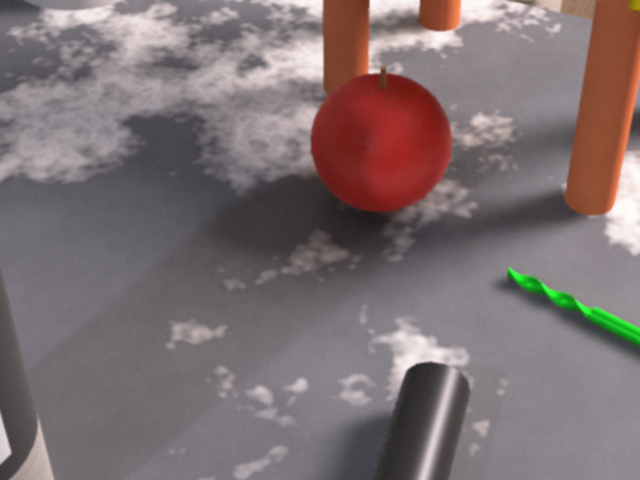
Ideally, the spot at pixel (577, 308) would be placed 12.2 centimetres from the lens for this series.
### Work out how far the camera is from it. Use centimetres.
The spot at pixel (577, 308) sits about 47.7 centimetres away.

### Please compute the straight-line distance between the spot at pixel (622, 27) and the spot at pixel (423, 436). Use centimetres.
roughly 17.9 centimetres

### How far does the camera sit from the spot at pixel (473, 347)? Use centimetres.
It's about 46.8 centimetres away.

